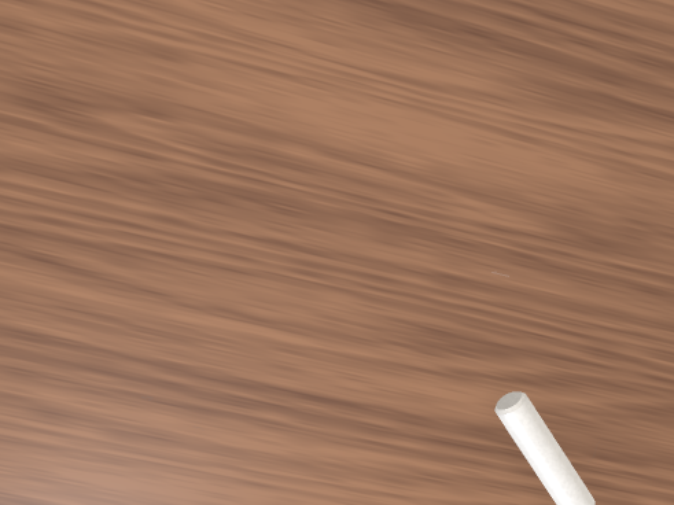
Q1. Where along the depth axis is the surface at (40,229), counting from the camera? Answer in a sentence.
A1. I'd say 12.2 cm.

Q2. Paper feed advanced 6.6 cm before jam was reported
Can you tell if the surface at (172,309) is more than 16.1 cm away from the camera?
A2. no

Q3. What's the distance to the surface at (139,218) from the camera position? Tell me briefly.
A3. 12.4 cm, roughly.

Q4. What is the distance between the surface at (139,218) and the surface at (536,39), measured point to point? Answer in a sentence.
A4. They're about 9.8 cm apart.

